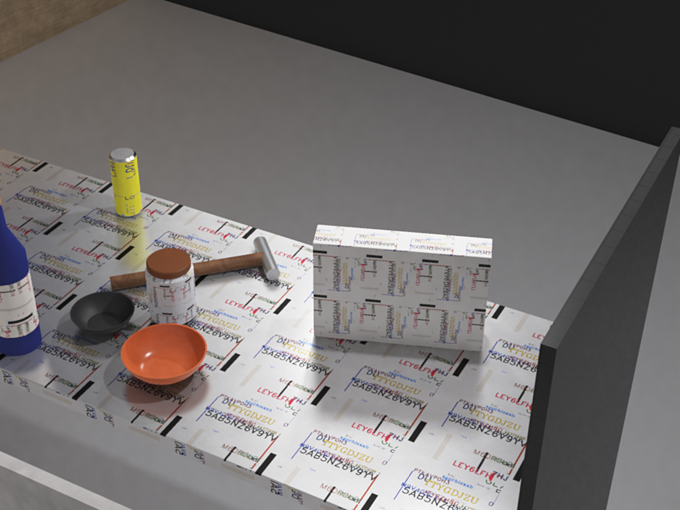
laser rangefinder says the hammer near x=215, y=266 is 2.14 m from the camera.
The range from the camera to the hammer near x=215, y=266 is 2.14 m.
